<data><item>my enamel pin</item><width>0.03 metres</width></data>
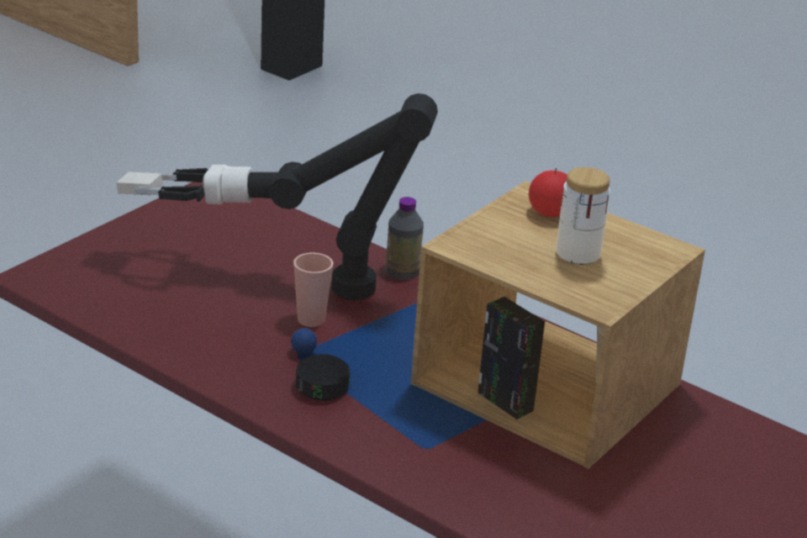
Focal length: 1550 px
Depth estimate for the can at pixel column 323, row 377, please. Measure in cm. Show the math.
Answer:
Physical size: about 8.2 cm
Opposite edges: (296, 377), (349, 377)
Apparent size = 349 - 296 = 53 px
Distance = focal length * physical size / apparent size = 1550 * 8.2 / 53 = 239.8 cm
